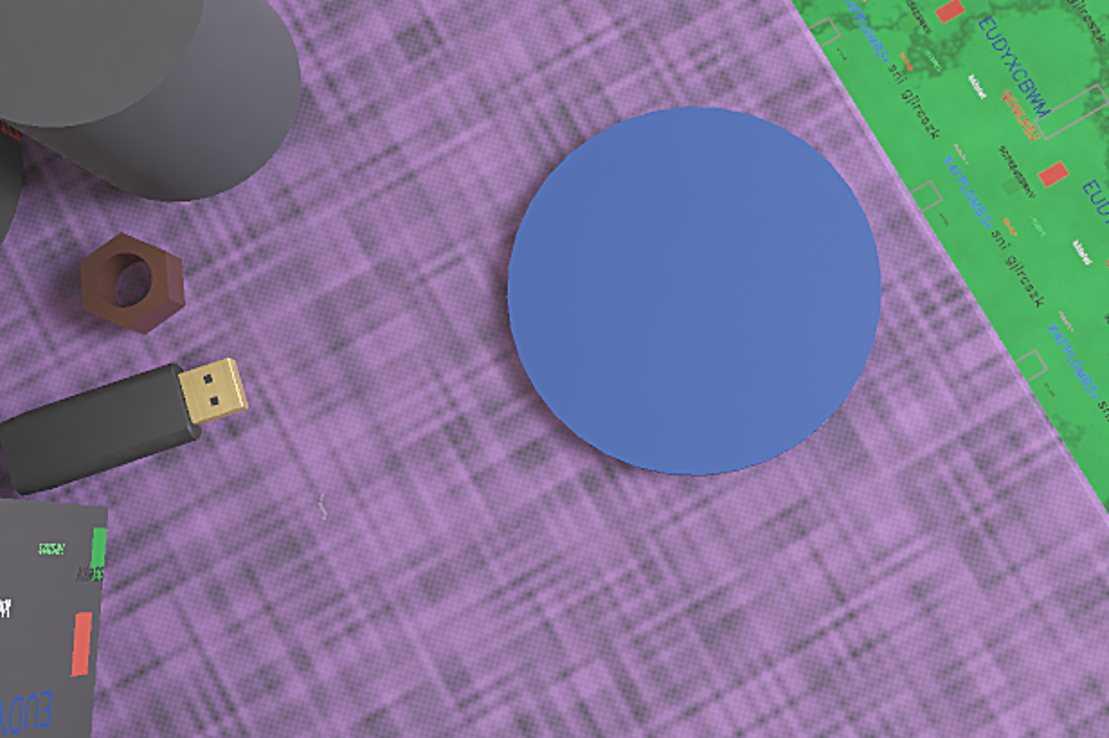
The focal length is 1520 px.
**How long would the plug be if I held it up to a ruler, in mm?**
54 mm

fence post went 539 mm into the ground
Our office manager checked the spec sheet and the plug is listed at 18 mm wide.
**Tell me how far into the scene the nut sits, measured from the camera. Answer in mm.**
349 mm

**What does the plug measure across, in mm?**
18 mm

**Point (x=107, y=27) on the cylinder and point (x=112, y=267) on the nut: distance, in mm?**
71 mm

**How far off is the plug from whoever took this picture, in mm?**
342 mm

